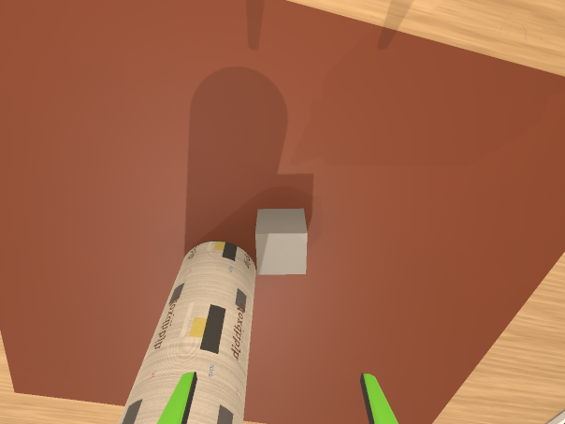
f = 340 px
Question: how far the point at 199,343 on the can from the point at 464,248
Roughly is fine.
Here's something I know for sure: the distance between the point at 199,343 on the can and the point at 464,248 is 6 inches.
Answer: 6 inches

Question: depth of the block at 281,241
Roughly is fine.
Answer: 6 inches

